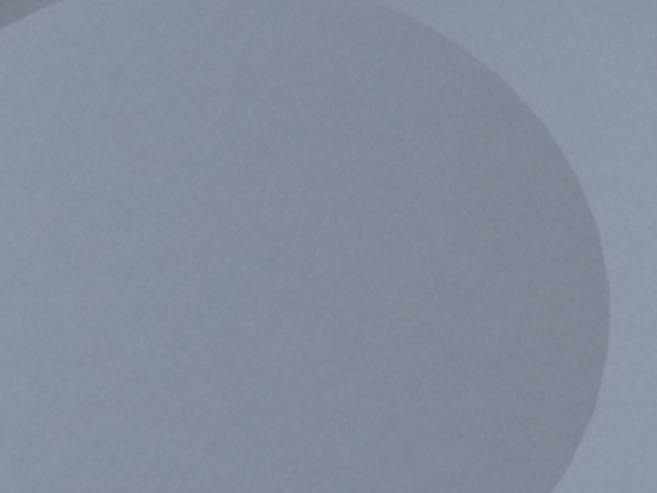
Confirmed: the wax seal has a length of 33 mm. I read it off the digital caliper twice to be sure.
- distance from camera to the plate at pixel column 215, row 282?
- 311 mm
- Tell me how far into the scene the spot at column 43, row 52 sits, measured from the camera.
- 334 mm
